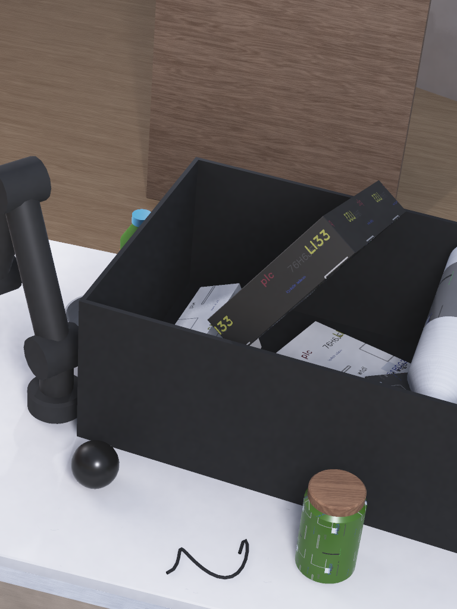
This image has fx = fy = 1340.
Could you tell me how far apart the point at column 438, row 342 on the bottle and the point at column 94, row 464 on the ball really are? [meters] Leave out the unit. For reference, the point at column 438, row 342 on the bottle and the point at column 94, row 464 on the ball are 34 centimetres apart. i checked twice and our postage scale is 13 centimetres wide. 0.34
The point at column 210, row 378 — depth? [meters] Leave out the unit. 1.23
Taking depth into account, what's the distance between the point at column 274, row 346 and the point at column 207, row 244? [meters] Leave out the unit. 0.14
